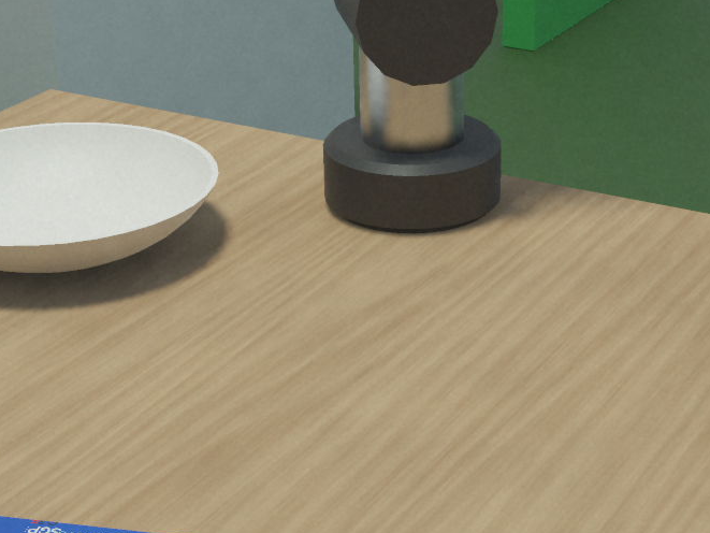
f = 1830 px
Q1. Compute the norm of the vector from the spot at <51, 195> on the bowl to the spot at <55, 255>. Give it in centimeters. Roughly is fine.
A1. 12 centimeters.

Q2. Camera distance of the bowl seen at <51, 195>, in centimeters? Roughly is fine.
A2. 91 centimeters.

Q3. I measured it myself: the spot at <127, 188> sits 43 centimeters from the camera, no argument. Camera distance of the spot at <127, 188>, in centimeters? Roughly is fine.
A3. 43 centimeters.

